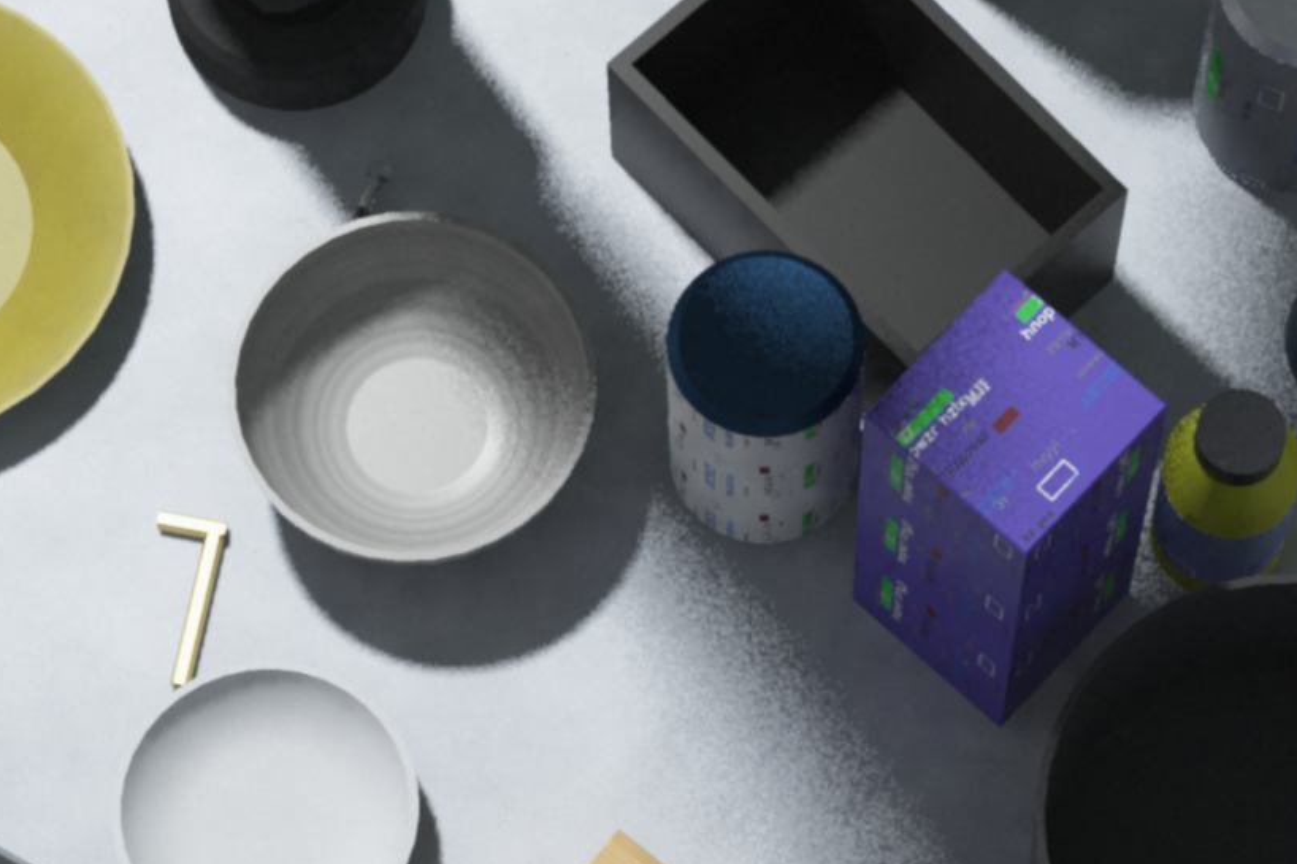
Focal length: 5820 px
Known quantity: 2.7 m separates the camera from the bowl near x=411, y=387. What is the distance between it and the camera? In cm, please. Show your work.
Distance from the camera ~ 270.0 cm (from the question)
Answer: 270.0 cm
